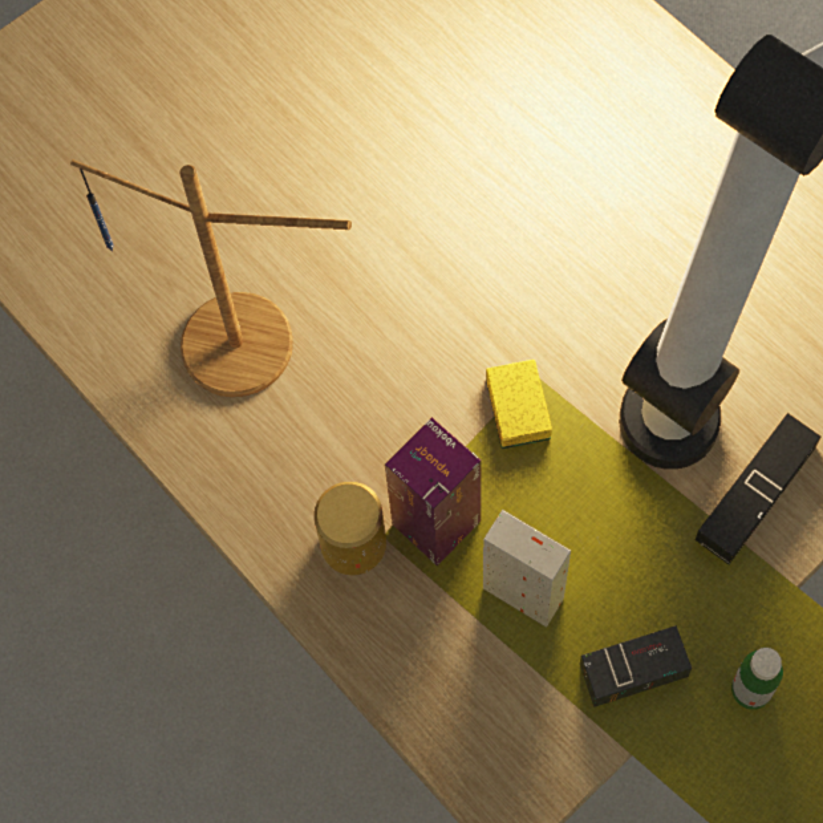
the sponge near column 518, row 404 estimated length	0.09 m
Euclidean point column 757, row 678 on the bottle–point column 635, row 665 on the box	0.14 m
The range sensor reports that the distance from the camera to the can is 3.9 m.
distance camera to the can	3.9 m
